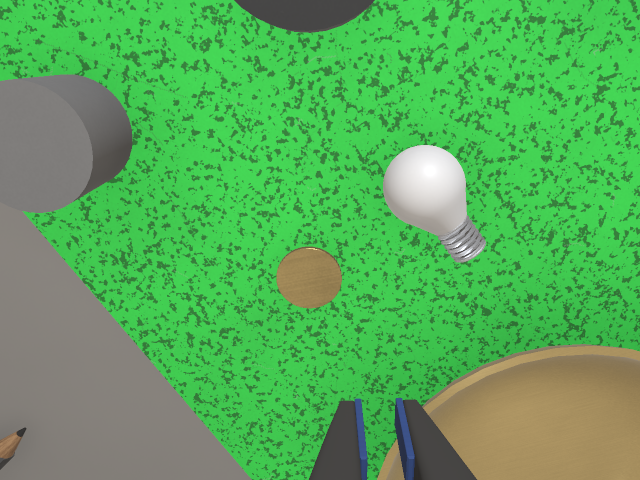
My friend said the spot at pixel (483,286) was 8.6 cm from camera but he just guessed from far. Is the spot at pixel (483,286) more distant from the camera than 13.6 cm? Yes.
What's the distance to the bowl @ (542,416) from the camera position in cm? Around 20.2 cm.
